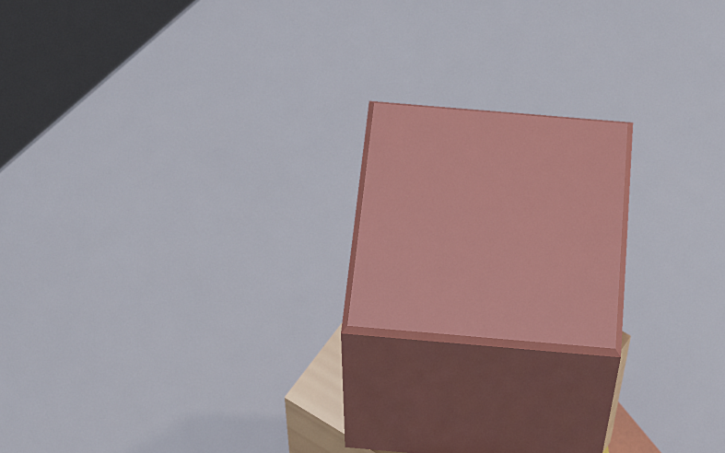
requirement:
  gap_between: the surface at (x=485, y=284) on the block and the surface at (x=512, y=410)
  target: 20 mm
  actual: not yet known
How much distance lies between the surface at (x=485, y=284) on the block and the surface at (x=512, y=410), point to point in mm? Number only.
24
